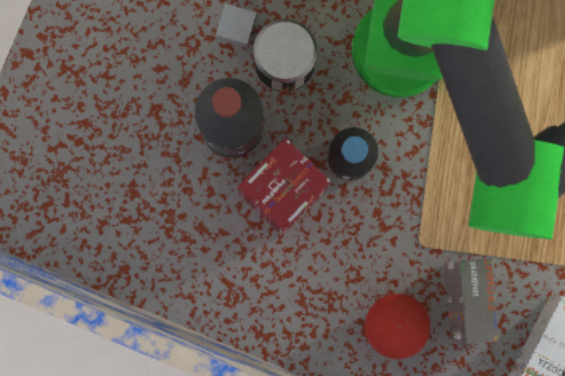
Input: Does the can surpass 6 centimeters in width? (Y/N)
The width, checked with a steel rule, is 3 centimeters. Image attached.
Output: N
